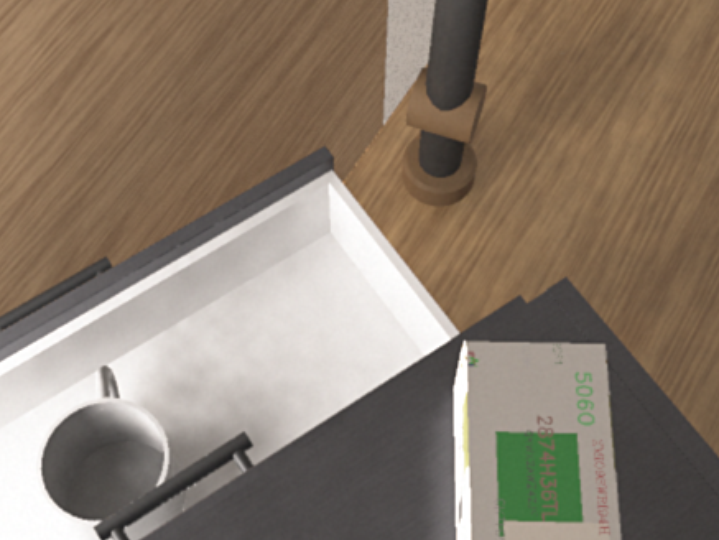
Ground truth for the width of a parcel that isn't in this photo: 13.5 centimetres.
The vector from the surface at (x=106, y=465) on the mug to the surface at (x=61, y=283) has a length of 13.5 centimetres.
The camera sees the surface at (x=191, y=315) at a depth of 94.6 centimetres.
